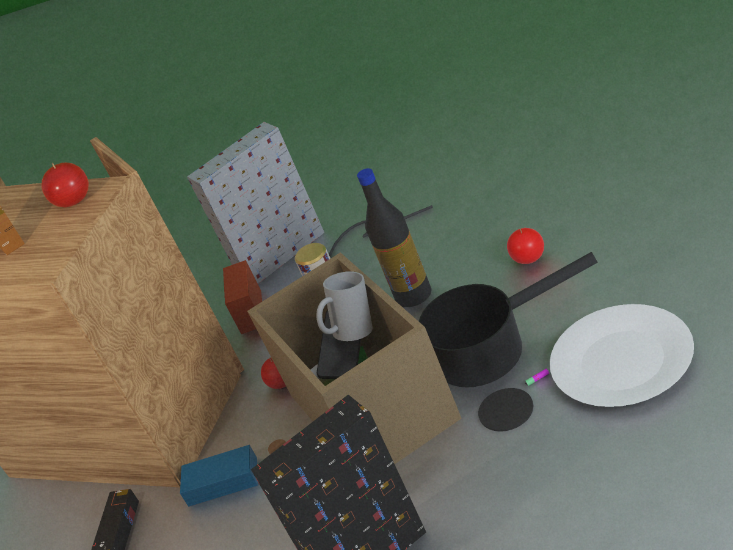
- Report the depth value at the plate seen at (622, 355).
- 6.7 feet.
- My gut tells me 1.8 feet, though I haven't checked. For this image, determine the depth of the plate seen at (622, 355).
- 6.7 feet.
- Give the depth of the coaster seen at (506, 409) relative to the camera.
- 6.6 feet.
